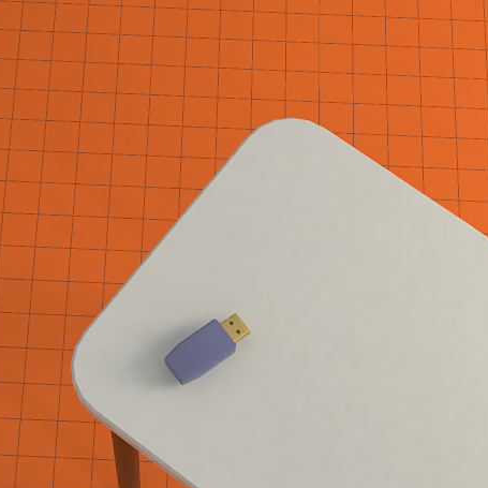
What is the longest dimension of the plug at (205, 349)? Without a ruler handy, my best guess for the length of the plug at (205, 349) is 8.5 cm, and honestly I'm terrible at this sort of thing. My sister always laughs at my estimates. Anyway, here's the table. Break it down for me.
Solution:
Depth ~ 37.6 cm
Edge pixels: (171, 372), (242, 322)
Apparent size = sqrt((242 - 171)**2 + (372 - 322)**2) = 87 px
Focal length ~ 1180 px
Physical size = depth * apparent size / focal length = 37.6 * 87 / 1180 = 2.8 cm
